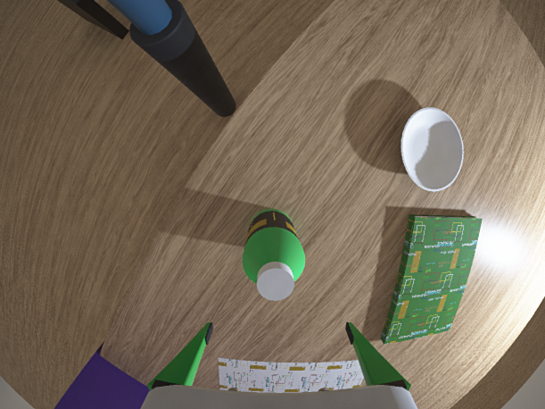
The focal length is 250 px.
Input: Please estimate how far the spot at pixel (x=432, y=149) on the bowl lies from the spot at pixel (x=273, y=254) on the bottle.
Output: ~0.3 m
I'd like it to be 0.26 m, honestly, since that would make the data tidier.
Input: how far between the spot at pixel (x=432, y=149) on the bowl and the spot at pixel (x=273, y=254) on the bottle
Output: 0.3 m or so.
